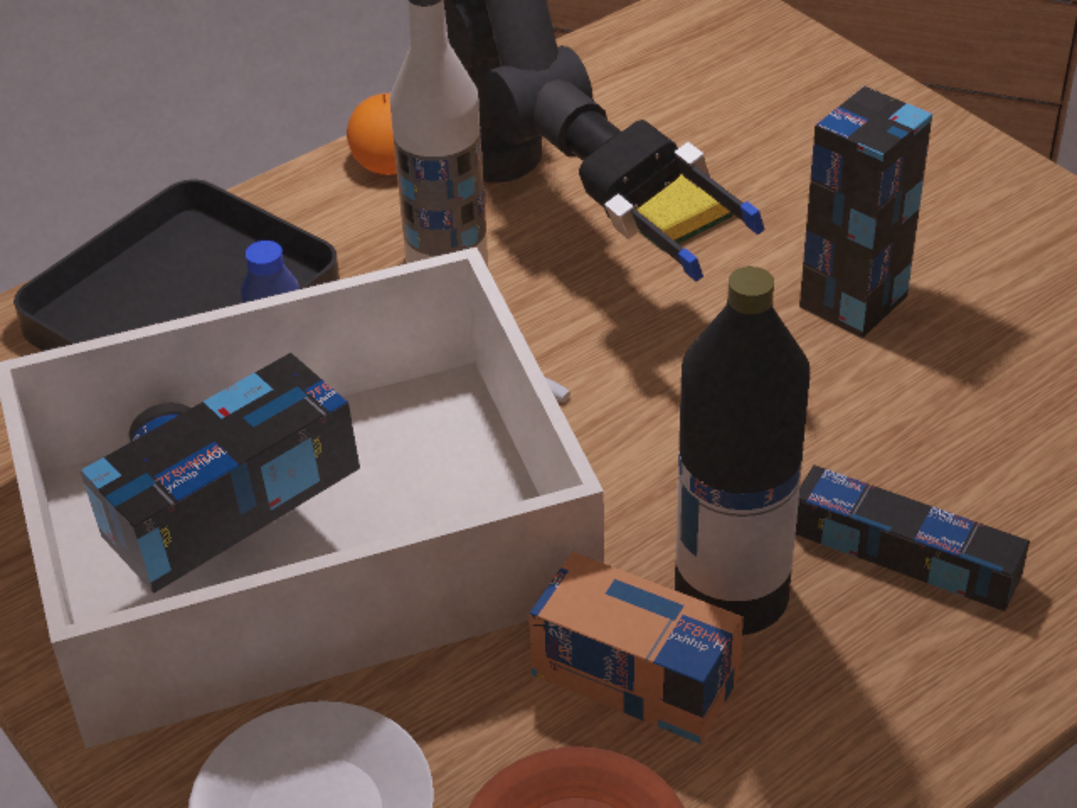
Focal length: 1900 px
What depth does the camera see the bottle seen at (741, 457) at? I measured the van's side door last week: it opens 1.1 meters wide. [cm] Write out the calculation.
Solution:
True size ≈ 8.5 cm
Endpoints: (679, 443), (802, 455)
Size in the image = √((802 - 679)² + (455 - 443)²) = 124 px
Depth = focal length × true size / size in the image = 1900 × 8.5 / 124 = 130.2 cm
